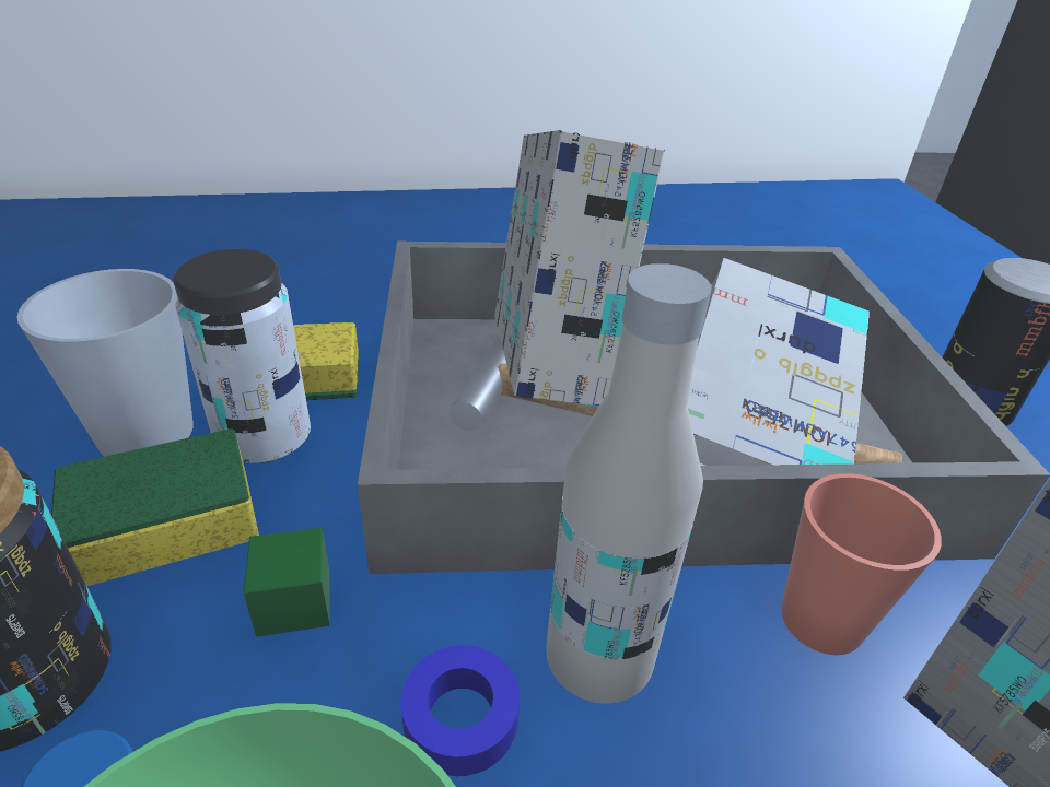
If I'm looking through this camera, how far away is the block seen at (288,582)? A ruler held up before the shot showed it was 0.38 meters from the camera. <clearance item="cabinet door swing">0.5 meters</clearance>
0.38 meters from the camera.
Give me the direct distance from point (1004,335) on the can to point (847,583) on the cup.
It comes to 0.284 meters.
